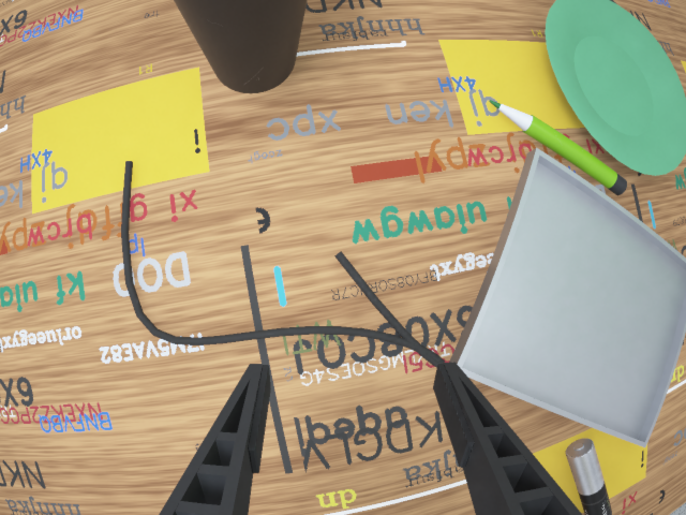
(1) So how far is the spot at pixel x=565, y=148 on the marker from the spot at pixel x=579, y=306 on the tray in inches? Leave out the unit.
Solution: 3.6
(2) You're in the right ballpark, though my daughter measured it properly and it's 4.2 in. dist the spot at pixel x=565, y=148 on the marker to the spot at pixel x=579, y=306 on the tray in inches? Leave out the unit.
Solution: 4.2
